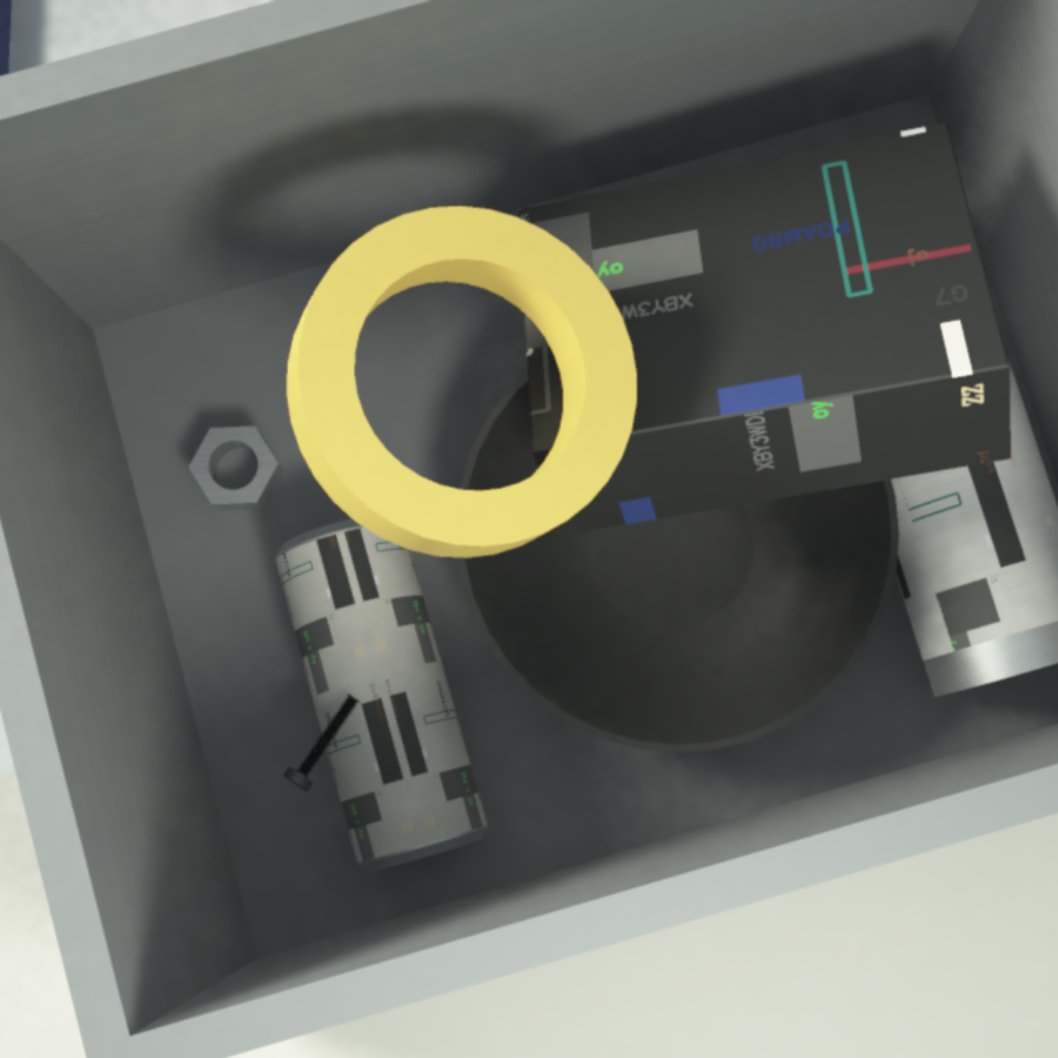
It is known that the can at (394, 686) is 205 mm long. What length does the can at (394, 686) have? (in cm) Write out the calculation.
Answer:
Real size ≈ 20.5 cm (your figure)
Answer: 20.5 cm
